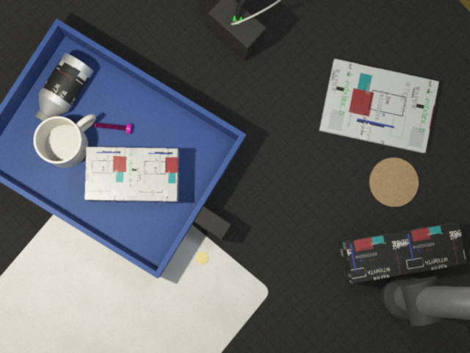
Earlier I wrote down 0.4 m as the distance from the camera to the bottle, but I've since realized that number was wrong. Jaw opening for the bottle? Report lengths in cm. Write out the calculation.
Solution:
Depth ≈ 143.4 cm
Edges: (46, 81), (75, 100)
Size in pixels = sqrt((75 - 46)^2 + (100 - 81)^2) = 35 px
Focal length ≈ 790 px
Real size = depth * size in pixels / focal length = 143.4 * 35 / 790 = 6.4 cm
